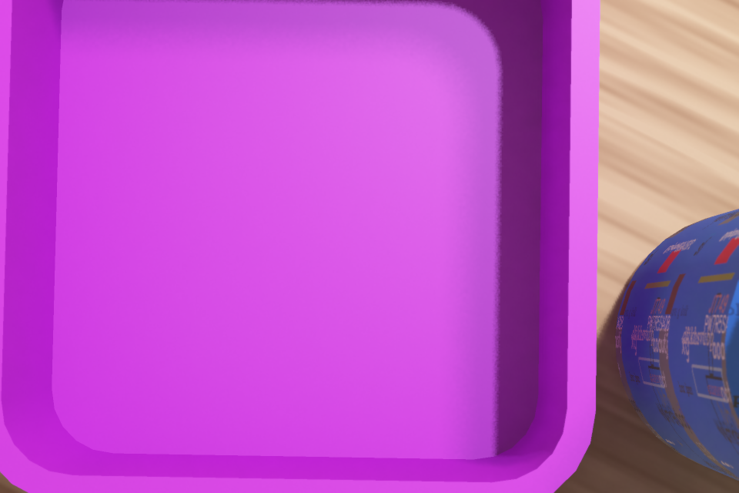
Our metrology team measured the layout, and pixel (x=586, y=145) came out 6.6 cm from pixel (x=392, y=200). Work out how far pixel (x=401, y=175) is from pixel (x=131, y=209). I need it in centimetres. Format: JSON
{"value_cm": 6.4}
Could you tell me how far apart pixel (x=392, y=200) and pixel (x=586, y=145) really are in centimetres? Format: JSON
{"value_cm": 6.6}
